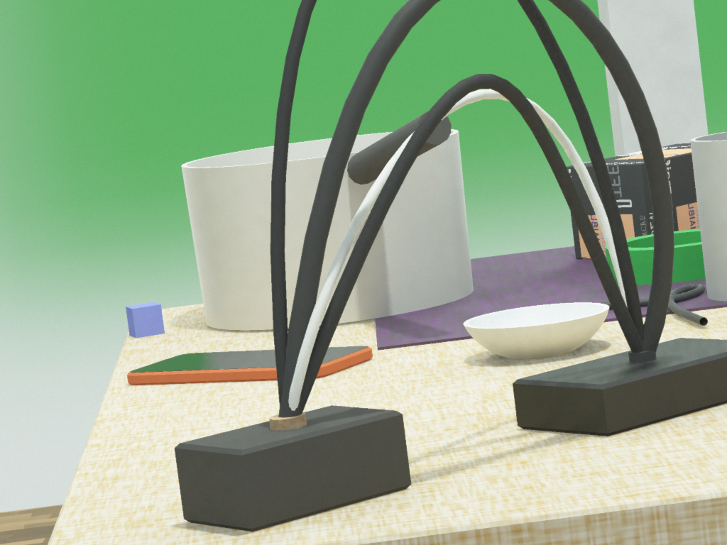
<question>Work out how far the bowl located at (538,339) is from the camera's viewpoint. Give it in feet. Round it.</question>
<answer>5</answer>
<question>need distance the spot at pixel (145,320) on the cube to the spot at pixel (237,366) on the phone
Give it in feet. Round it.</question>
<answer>1</answer>
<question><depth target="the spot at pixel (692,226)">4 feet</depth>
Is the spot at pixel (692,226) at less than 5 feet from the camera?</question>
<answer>yes</answer>
